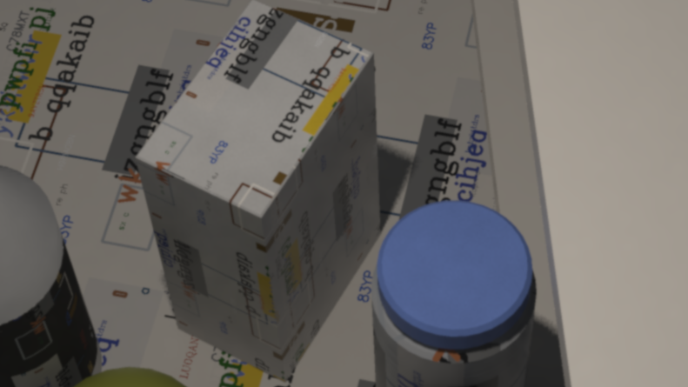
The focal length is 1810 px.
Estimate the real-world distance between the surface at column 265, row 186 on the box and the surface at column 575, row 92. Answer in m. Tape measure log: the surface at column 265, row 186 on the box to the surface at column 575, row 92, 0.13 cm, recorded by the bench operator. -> That 0.13 cm doesn't fit this picture. I'd estimate 0.13m.
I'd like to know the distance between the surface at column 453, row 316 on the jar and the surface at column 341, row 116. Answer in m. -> 0.11m
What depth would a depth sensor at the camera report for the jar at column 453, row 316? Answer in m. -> 0.69m
